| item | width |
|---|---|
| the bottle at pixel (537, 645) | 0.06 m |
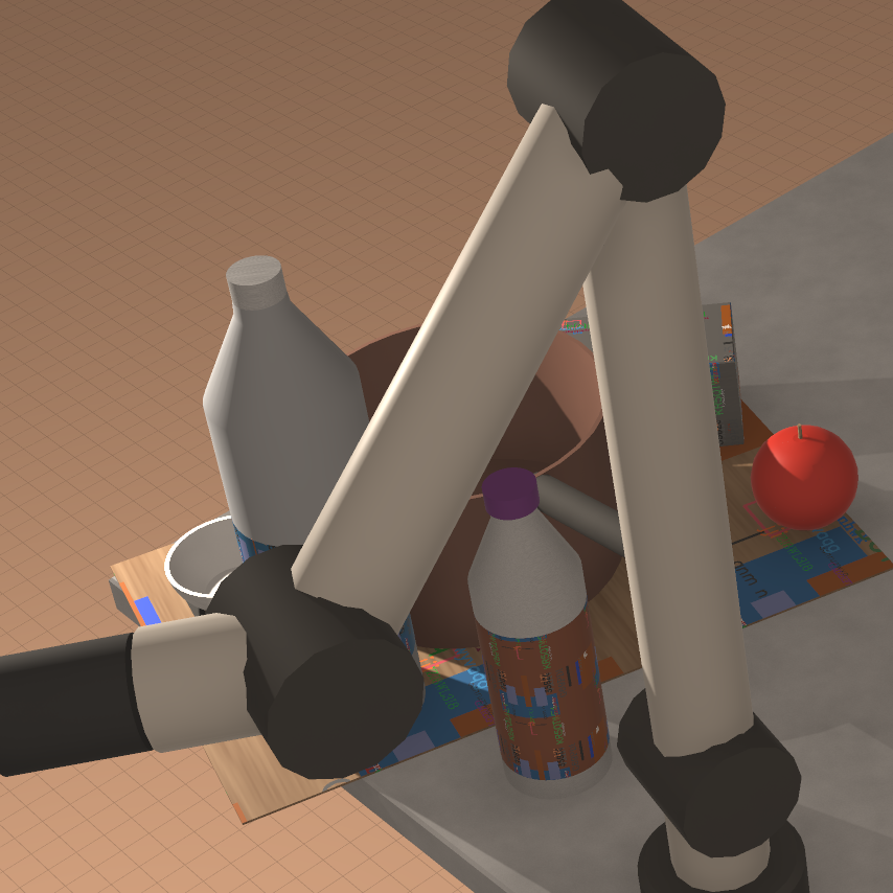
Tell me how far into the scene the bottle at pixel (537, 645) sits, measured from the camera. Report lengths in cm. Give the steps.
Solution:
True size = 6.0 cm (your figure)
Edge pixels: (479, 642), (591, 623)
Size in the image = √((591 - 479)² + (642 - 623)²) = 114 px
Focal length ≈ 2720 px
Depth = focal length × true size / size in the image = 2720 × 6.0 / 114 = 143.2 cm
